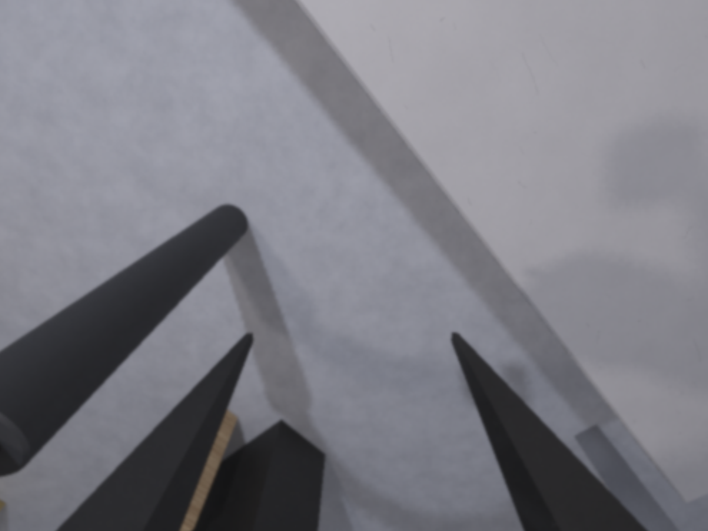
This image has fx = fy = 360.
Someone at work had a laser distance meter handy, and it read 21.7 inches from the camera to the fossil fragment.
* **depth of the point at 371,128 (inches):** 30.9
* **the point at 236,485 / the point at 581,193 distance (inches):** 44.7
